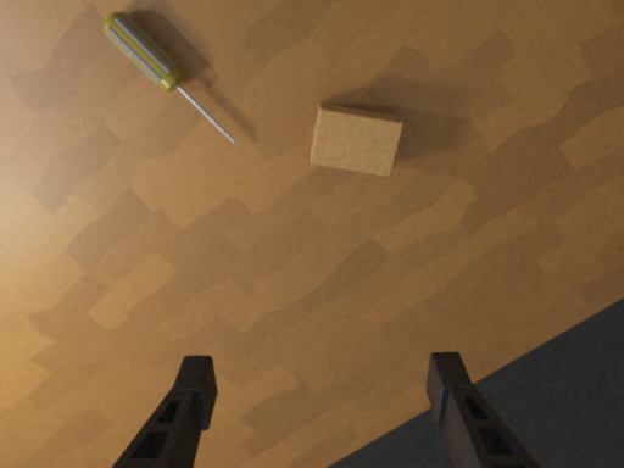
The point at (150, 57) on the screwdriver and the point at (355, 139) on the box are 6.4 inches apart.
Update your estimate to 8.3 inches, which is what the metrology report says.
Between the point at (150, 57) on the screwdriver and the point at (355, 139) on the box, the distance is 8.3 inches.
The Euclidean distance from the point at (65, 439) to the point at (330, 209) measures 20.9 inches.
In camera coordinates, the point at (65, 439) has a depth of 26.6 inches.
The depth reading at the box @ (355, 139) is 18 inches.
